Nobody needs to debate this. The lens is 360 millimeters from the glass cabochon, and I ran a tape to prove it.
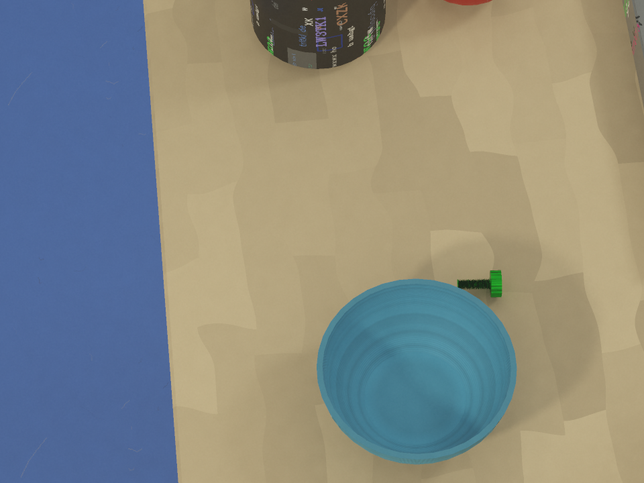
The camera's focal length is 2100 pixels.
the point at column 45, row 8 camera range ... 2004 millimeters.
